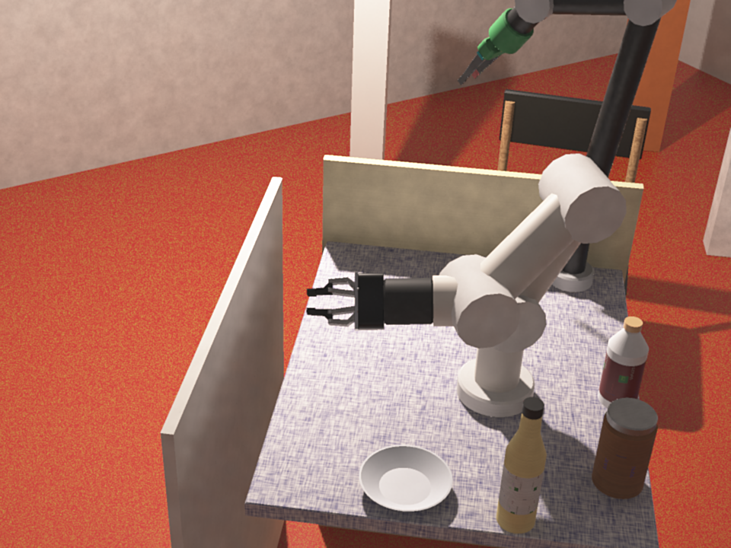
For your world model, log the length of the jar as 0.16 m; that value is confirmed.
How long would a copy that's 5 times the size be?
0.8 m
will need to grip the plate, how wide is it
0.14 m
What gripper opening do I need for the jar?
0.08 m
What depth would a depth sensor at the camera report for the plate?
1.67 m
